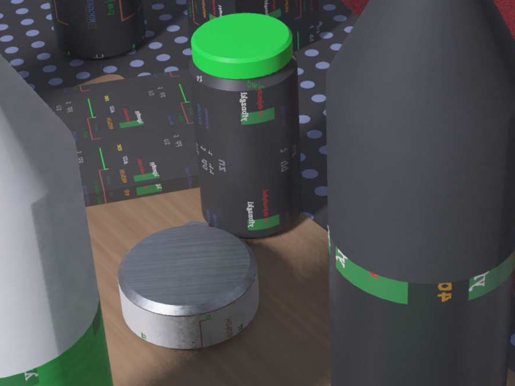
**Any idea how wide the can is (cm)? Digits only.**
8.2

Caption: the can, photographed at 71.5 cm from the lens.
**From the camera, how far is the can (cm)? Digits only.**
71.5

